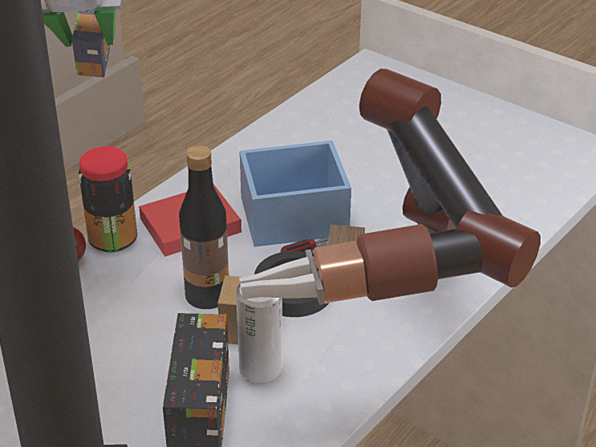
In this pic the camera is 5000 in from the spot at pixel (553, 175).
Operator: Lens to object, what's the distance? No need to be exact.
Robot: I think there's been a mix-up: it looks like 67 in, not 5000 in.
